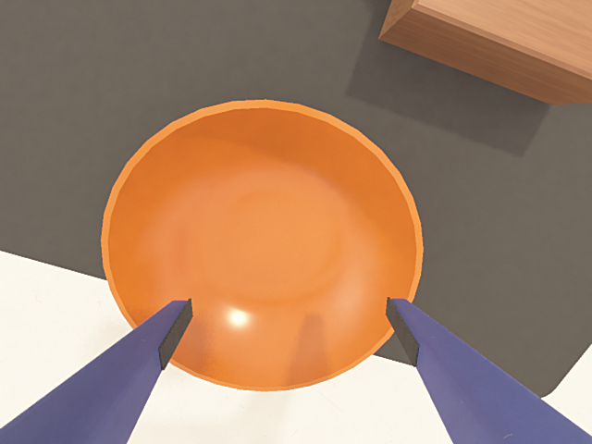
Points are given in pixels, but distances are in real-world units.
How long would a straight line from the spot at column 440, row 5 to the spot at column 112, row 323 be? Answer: It comes to 24.8 cm.
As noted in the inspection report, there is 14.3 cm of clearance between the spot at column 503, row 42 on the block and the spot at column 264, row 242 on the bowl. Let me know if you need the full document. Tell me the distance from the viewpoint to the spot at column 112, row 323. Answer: 20 cm from the camera.
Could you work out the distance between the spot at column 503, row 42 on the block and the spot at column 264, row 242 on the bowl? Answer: That's given as 14.3 cm.
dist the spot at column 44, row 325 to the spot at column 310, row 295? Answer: 18 cm
